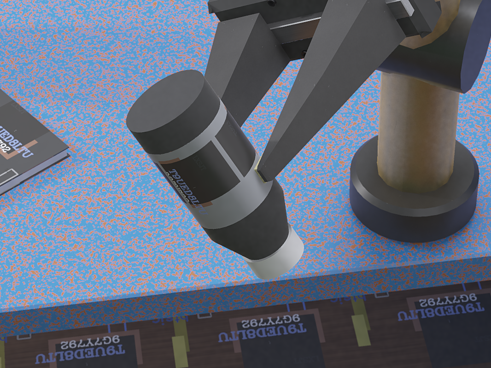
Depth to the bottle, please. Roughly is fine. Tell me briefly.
Estimated at 80 cm.
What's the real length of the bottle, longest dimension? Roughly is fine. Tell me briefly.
I make the bottle about 12 cm.
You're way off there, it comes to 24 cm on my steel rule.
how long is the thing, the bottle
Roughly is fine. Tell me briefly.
I'll go with the given 24 cm.
